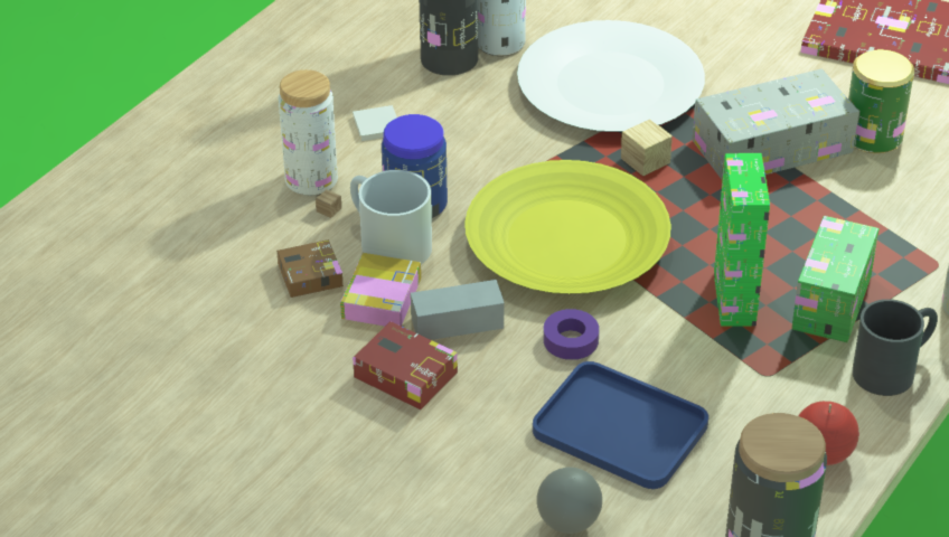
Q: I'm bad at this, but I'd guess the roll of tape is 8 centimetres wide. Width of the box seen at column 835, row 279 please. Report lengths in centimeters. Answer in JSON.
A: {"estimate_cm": 8}
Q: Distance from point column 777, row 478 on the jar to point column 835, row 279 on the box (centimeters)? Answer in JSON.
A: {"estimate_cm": 38}
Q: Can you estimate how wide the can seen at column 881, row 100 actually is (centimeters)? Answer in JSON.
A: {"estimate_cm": 7}
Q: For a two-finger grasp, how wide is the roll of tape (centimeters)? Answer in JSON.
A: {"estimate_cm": 6}
